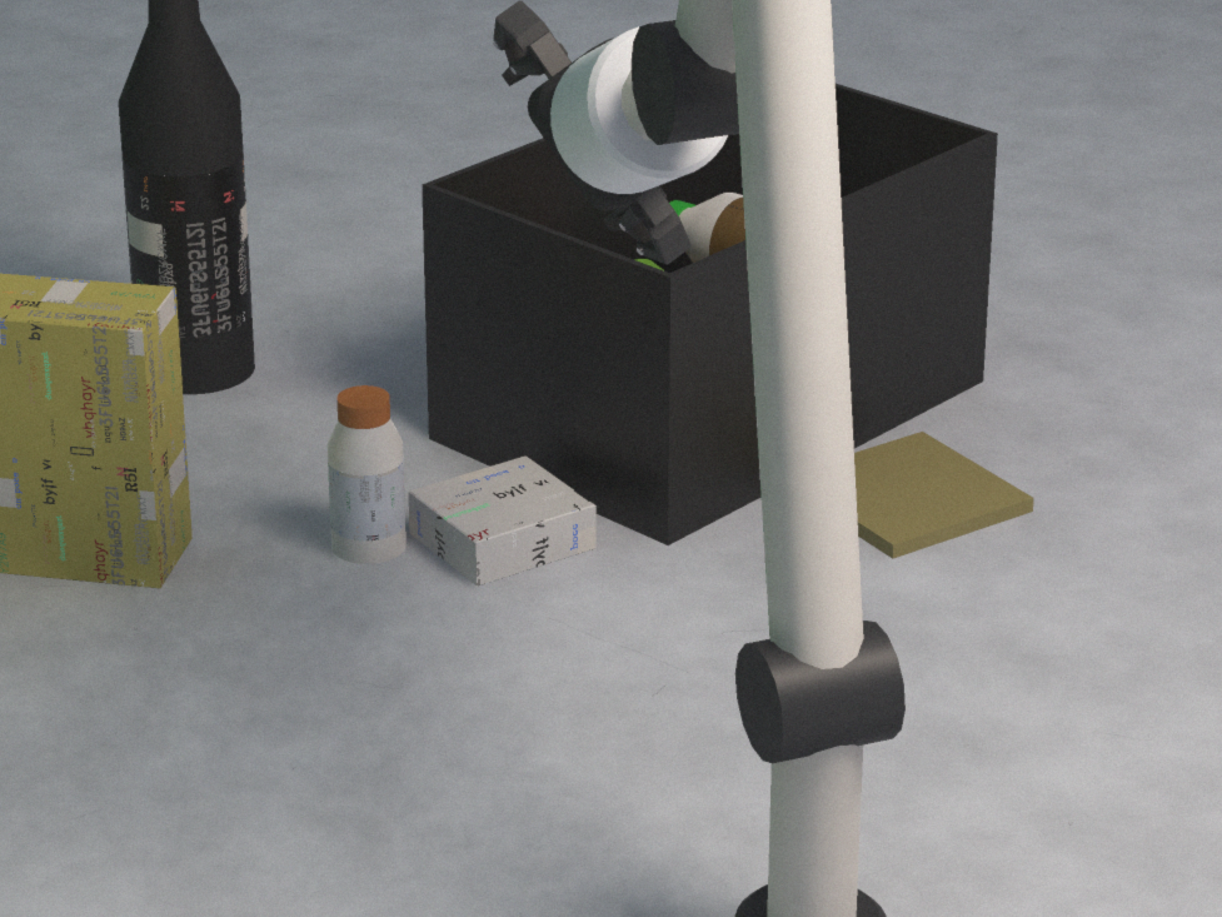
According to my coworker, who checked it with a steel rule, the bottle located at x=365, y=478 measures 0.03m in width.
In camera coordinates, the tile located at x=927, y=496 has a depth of 1.35m.
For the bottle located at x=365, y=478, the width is 0.03m.
